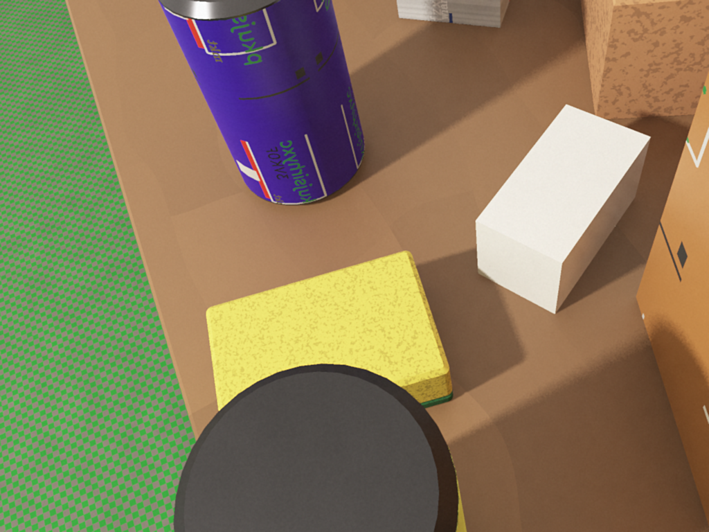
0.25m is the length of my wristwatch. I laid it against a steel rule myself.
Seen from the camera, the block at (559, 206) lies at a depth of 0.29m.
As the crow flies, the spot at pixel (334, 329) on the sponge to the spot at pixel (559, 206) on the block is 0.1m.
